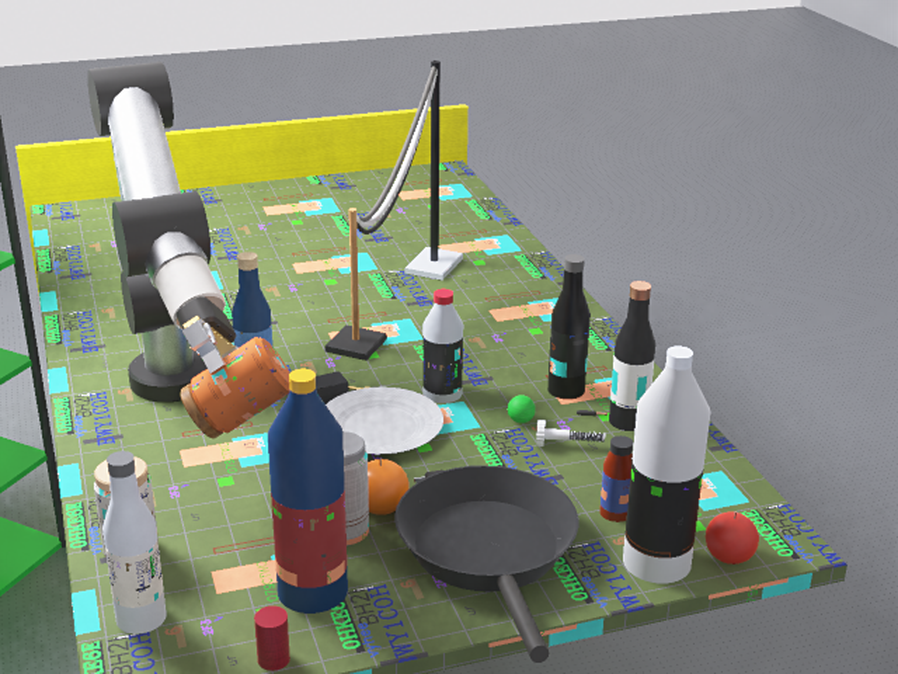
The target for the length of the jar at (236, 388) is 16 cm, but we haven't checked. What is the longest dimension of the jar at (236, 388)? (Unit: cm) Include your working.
Depth ≈ 154.5 cm
Edges: (192, 417), (281, 358)
Size in the image = √((281 − 192)² + (417 − 358)²) = 107 px
Focal length ≈ 1280 px
Actual size = depth × size in the image ÷ focal length = 154.5 × 107 ÷ 1280 = 12.9 cm
